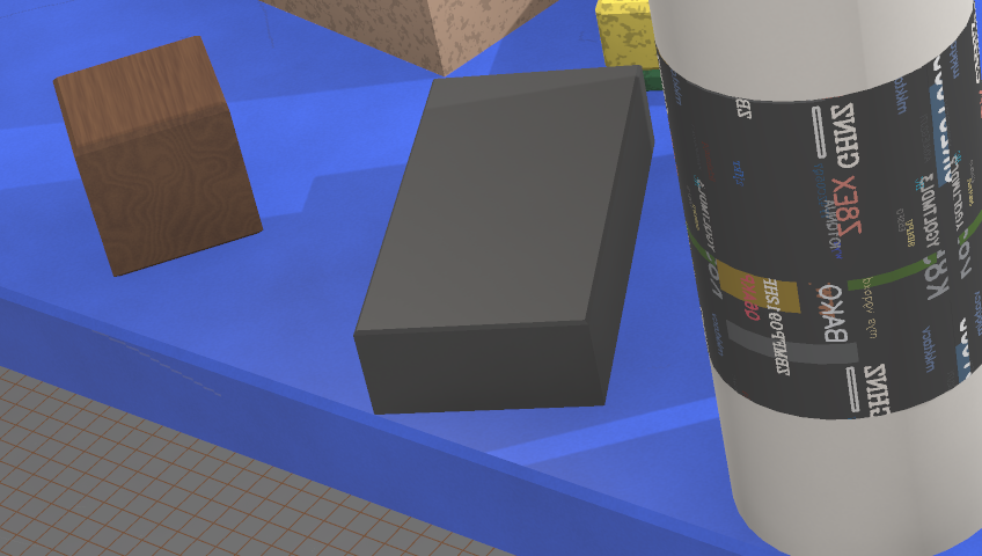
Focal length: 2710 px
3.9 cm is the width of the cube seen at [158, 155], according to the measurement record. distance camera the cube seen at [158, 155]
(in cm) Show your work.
True size = 3.9 cm (your figure)
Edge pixels: (82, 178), (234, 131)
Size in the image = sqrt((234 - 82)**2 + (178 - 131)**2) = 159 px
Distance = focal length * true size / size in the image = 2710 * 3.9 / 159 = 66.5 cm
